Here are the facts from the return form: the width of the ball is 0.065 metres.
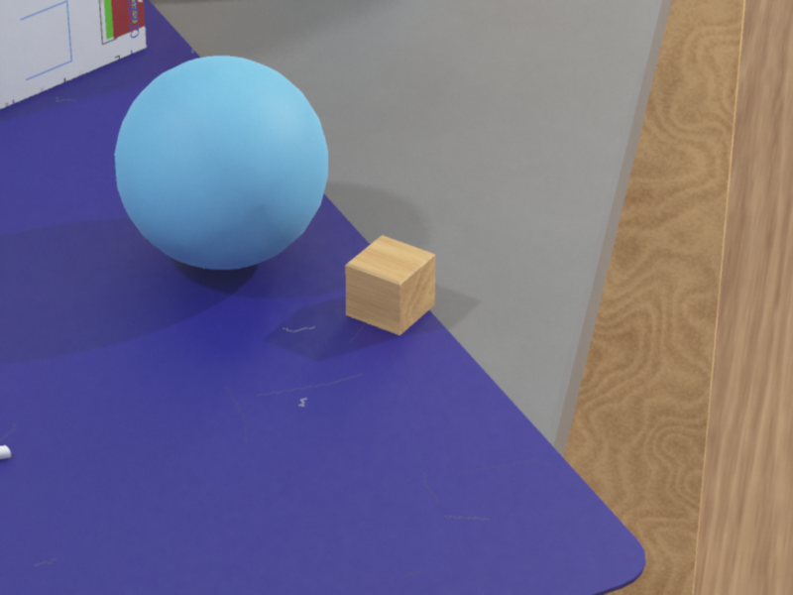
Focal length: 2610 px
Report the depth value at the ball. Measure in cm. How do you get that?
True span ≈ 6.5 cm, as given
Edge pixels: (115, 162), (327, 162)
Span in pixels = 327 − 115 = 212 px
Distance = focal length × true span ÷ span in pixels = 2610 × 6.5 ÷ 212 = 80.0 cm
